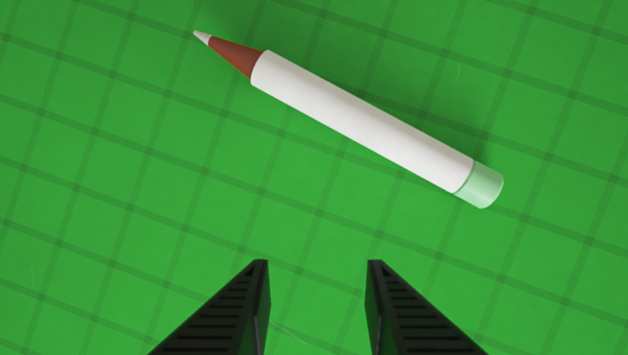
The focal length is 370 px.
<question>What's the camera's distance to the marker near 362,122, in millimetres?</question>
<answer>Around 127 millimeters.</answer>
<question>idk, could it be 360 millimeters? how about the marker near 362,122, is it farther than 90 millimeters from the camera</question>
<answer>Yes.</answer>
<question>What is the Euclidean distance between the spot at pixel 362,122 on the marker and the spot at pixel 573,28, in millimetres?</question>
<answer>Around 87 millimeters.</answer>
